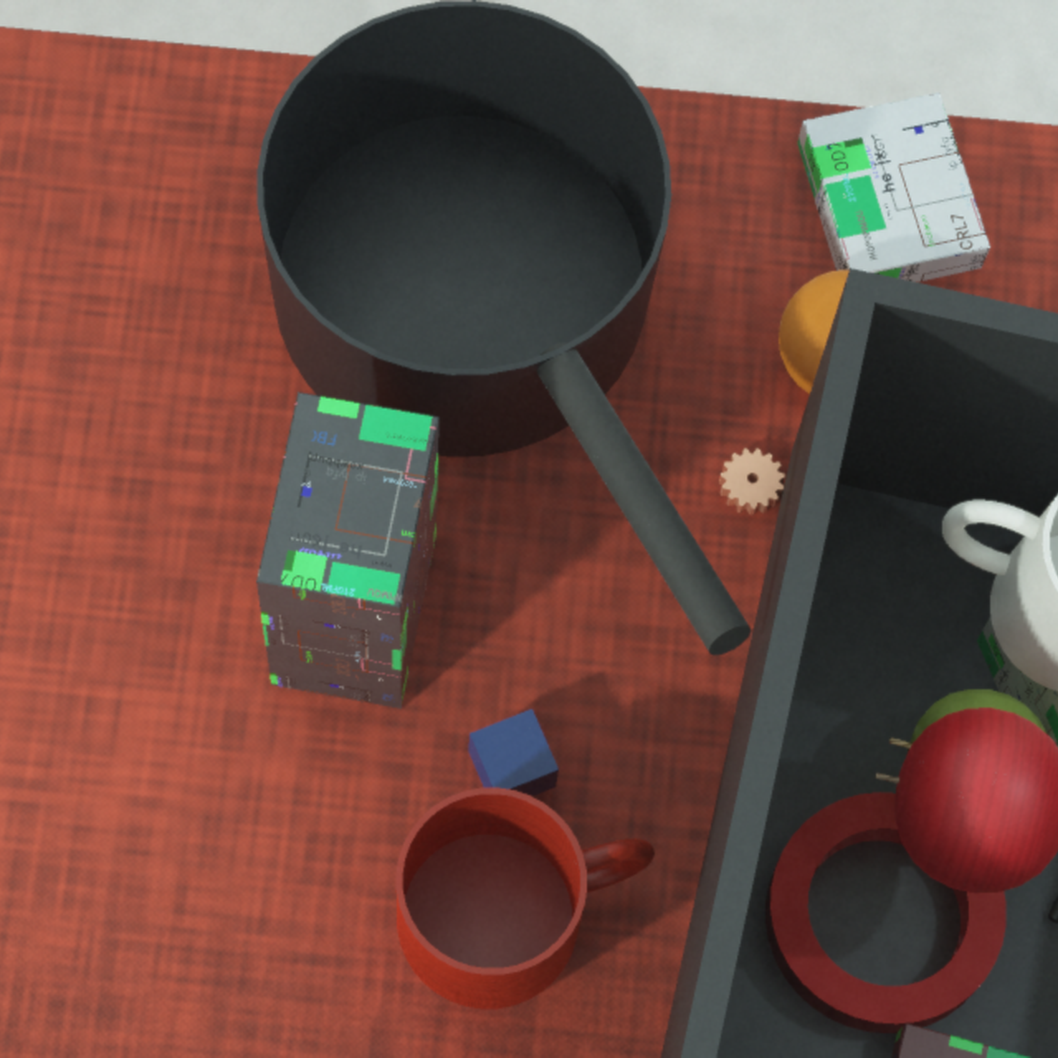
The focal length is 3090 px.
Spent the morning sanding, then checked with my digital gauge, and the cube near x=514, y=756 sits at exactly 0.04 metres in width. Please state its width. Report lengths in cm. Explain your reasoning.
Real span ~ 4.0 cm (from the question)
So the width is 4.0 cm.
